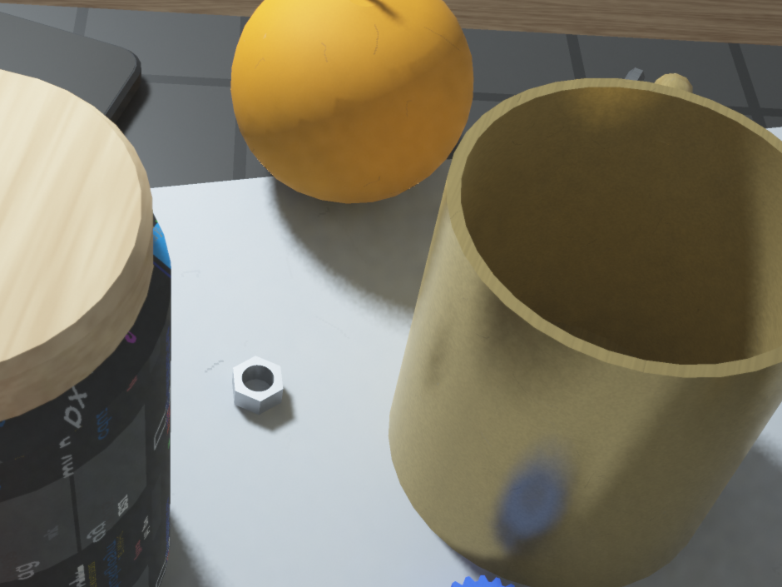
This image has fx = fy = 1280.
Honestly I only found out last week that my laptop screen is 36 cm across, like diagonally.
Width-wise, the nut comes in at 1.3 cm.
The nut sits 34.7 cm from the camera.
